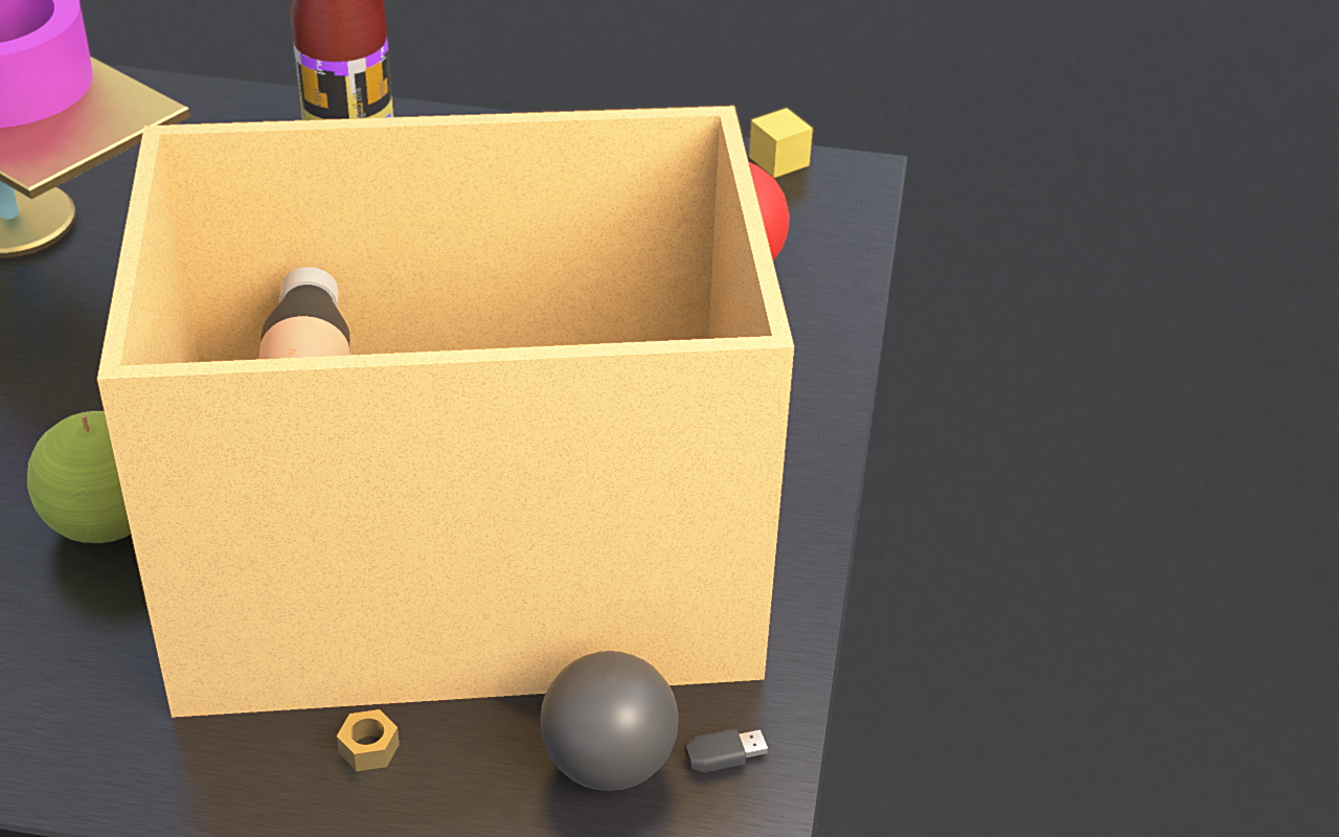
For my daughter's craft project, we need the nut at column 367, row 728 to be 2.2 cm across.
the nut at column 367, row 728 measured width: 2.9 cm
